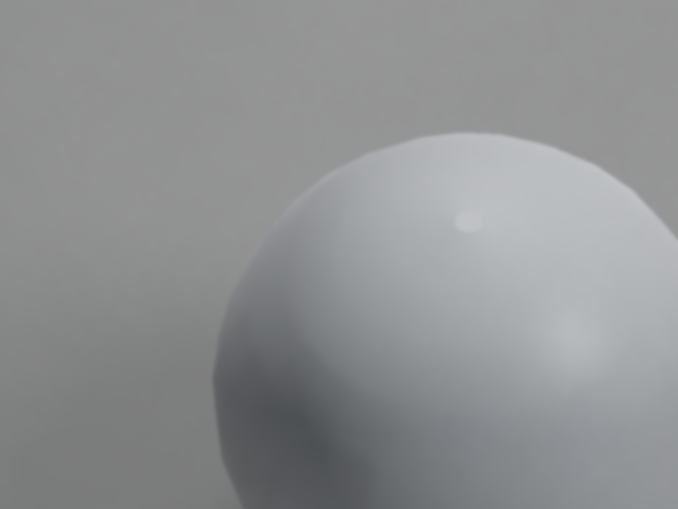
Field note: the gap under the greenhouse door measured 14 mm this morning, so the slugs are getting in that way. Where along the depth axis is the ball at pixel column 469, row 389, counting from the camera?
About 389 mm.
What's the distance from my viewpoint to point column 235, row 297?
About 414 mm.
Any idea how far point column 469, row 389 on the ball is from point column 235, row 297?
About 38 mm.
